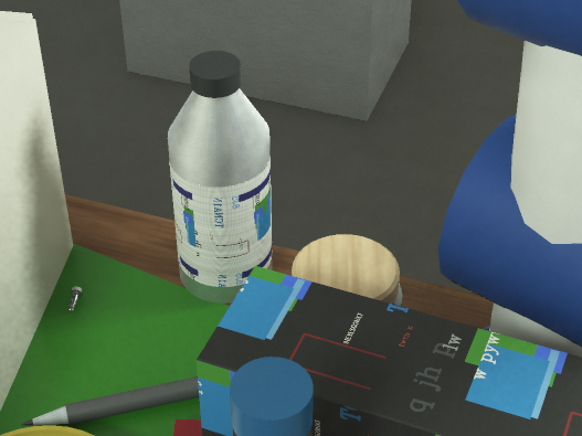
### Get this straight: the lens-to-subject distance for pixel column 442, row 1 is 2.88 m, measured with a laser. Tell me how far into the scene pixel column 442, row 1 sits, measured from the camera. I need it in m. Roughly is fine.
2.88 m.

